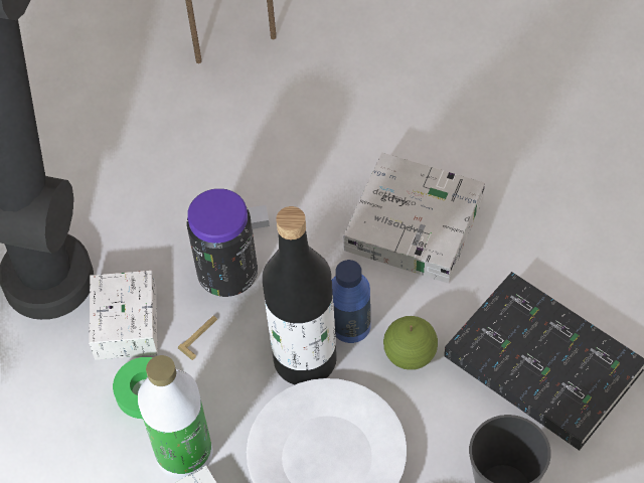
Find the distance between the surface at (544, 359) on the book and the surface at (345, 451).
Roughly 0.26 meters.
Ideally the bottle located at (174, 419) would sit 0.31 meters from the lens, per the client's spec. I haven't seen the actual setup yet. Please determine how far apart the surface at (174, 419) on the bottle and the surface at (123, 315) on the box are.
About 0.23 meters, straight-line.
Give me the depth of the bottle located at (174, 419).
I'd say 1.55 meters.
